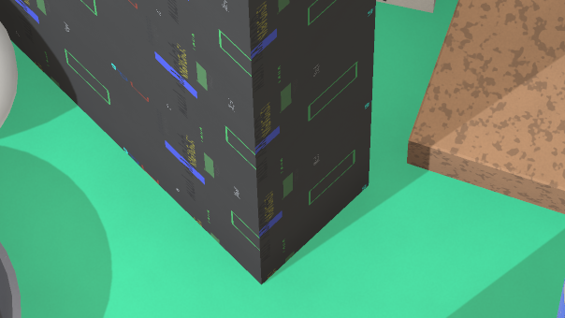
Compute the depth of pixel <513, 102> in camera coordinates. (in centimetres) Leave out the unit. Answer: 132.6
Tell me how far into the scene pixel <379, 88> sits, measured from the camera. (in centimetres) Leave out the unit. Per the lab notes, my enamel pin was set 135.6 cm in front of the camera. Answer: 135.7
